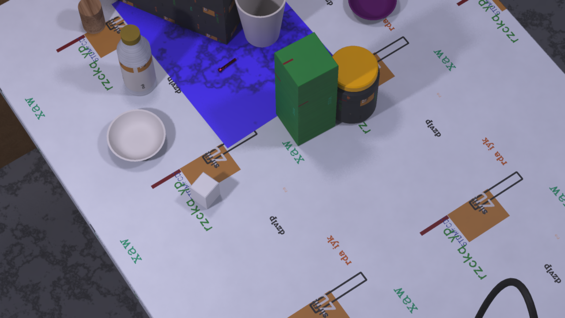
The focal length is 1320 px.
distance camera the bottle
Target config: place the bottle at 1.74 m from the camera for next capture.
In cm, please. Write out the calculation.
True span ≈ 5.1 cm
Opposite edges: (119, 63), (152, 56)
Span in pixels = √((152 - 119)² + (63 - 56)²) = 34 px
Distance = focal length × true span / span in pixels = 1320 × 5.1 / 34 = 198.0 cm
